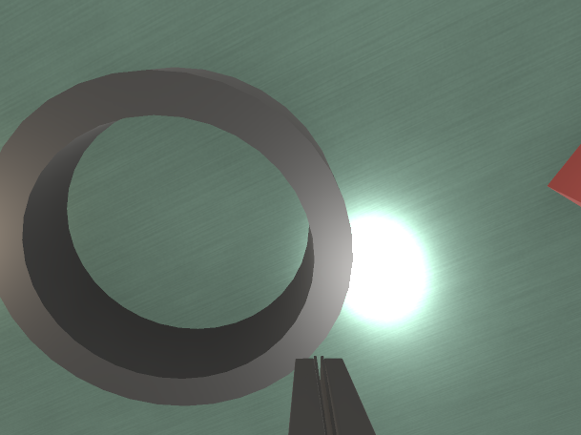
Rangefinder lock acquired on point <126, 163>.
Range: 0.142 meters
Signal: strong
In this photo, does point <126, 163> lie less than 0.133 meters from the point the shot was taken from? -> no
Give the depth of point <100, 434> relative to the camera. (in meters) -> 0.184 meters
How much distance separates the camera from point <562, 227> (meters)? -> 0.153 meters
